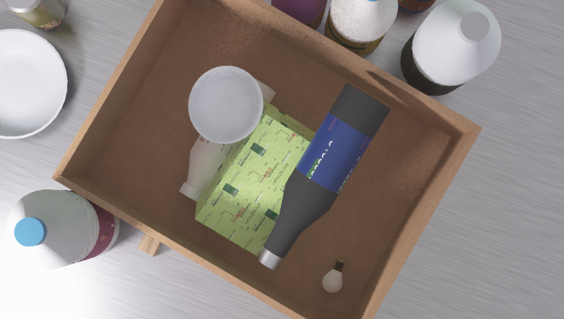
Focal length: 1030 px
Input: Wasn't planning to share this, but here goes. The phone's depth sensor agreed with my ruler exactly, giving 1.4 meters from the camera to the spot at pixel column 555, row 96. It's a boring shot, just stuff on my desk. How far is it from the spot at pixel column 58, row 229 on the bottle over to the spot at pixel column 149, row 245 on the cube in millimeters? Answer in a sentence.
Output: The spot at pixel column 58, row 229 on the bottle and the spot at pixel column 149, row 245 on the cube are 266 millimetres apart.
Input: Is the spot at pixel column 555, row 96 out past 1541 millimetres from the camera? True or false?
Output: false
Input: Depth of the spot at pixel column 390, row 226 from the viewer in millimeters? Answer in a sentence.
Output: Seen from the camera, the spot at pixel column 390, row 226 lies at a depth of 1389 millimetres.
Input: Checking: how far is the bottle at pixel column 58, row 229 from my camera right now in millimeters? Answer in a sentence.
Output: The distance between the lens and the bottle at pixel column 58, row 229 is 1110 millimetres.
